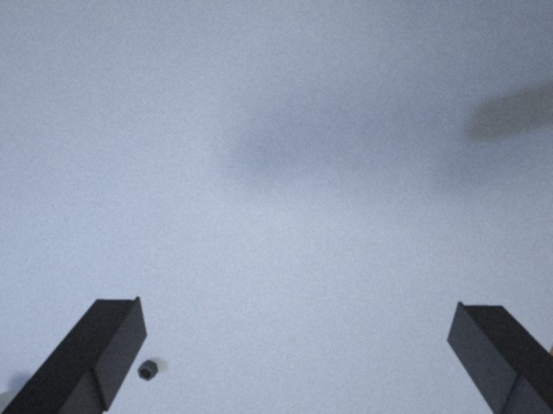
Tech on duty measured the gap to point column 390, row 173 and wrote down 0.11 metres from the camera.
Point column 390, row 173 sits 0.11 metres from the camera.
